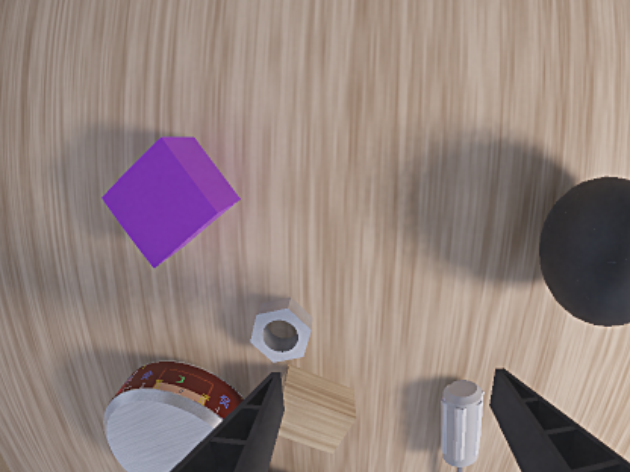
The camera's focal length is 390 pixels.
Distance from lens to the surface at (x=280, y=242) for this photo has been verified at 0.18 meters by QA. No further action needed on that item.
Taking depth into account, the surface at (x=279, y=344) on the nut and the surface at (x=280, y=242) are 0.05 meters apart.
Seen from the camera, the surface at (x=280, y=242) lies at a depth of 0.18 meters.
